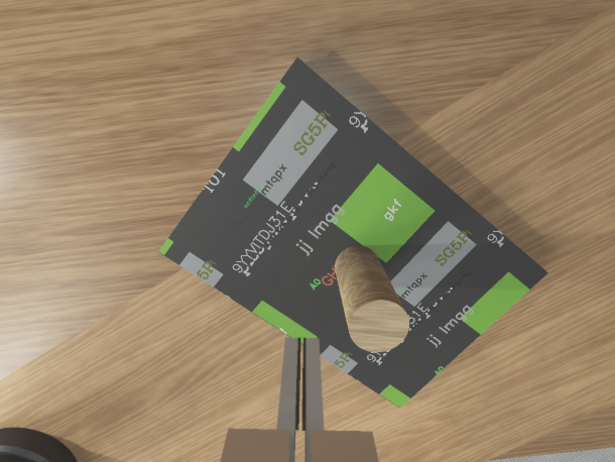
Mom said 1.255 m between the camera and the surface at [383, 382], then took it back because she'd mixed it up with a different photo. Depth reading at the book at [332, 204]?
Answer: 0.238 m
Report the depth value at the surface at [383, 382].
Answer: 0.288 m
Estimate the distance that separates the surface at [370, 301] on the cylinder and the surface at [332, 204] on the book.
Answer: 0.077 m
